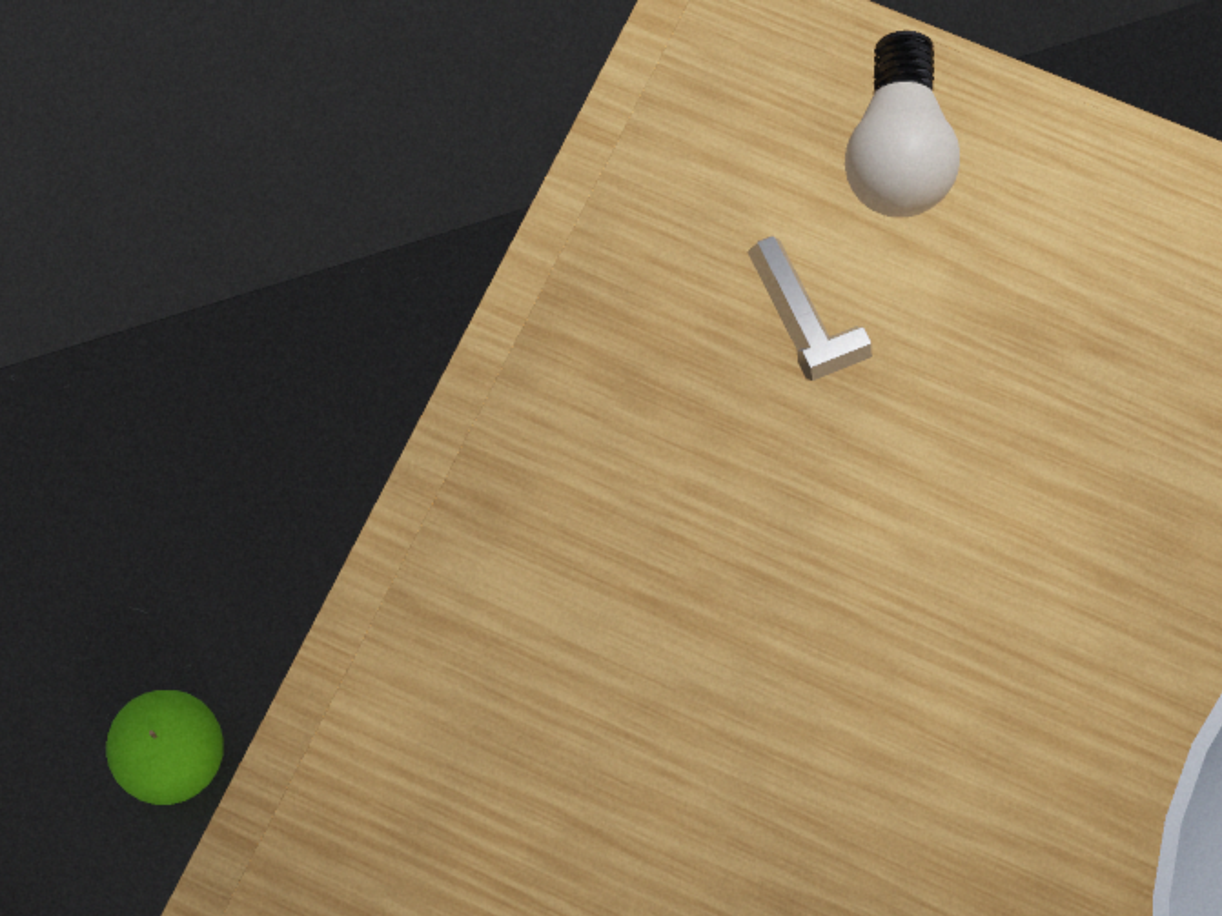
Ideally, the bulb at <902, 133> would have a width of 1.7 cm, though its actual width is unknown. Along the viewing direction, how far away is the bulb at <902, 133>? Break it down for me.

Physical size ≈ 2.0 cm
Endpoints: (858, 124), (949, 124)
Apparent size = 949 − 858 = 91 px
Focal length ≈ 1800 px
Distance = focal length × physical size / apparent size = 1800 × 2.0 / 91 = 39.6 cm
